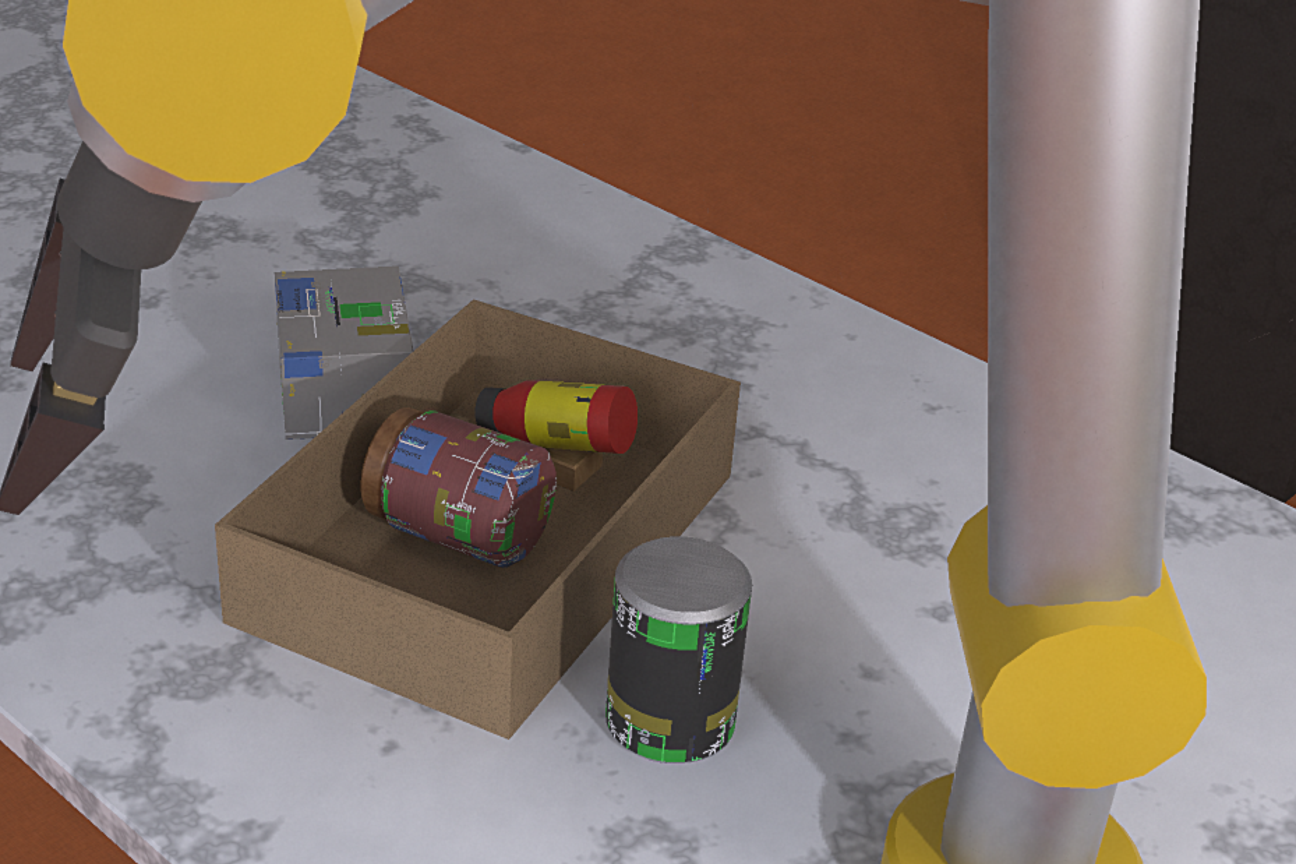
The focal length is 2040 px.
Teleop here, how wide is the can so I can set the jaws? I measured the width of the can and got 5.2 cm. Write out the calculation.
True size = 5.2 cm (given)
Answer: 5.2 cm
